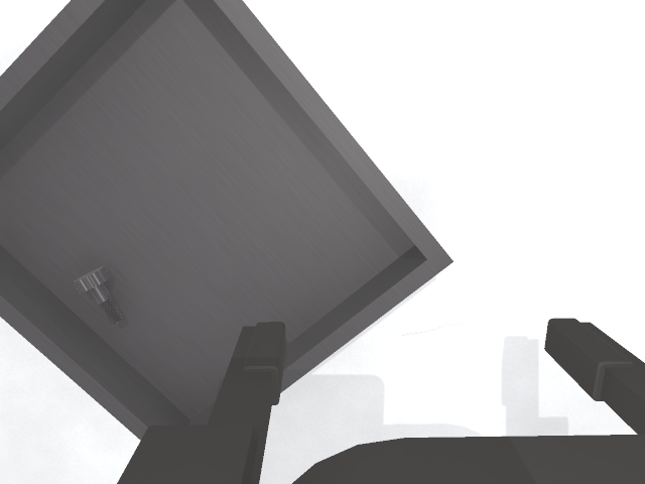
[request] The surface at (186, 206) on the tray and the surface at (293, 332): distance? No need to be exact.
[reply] 7 centimeters
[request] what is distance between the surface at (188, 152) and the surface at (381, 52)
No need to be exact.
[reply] 8 centimeters
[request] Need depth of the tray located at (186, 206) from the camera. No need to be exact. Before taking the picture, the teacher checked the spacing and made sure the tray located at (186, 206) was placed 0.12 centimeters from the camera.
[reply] About 17 centimeters, going by the photo. Is 0.12 centimeters a typo?
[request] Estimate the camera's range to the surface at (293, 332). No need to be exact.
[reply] 18 centimeters
